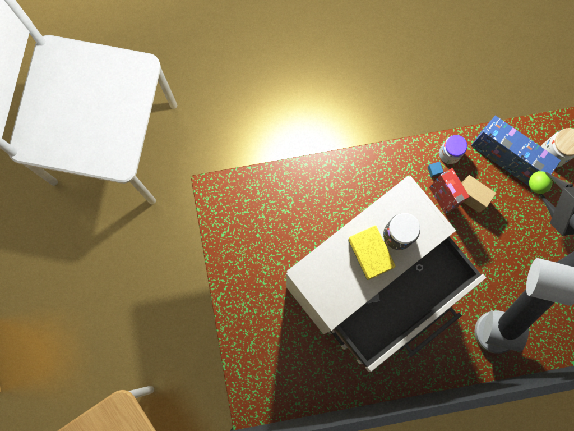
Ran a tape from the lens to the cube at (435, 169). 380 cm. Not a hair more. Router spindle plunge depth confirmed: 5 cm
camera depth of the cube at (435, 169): 380 cm.
